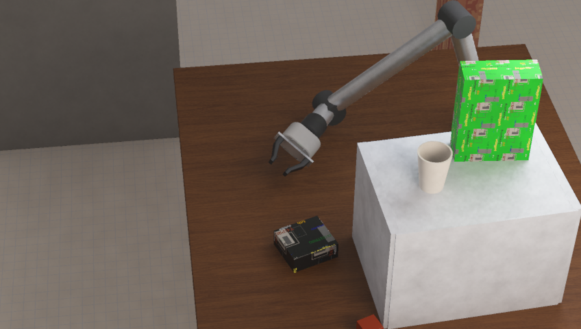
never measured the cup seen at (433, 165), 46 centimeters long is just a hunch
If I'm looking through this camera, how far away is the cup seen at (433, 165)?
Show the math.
Real span ≈ 9.9 cm
Endpoints: (423, 191), (438, 141)
Apparent span = √((438 - 423)² + (191 - 141)²) = 52 px
Focal length ≈ 1230 px
Depth = focal length · real span / apparent span = 1230 · 9.9 / 52 = 234.2 cm
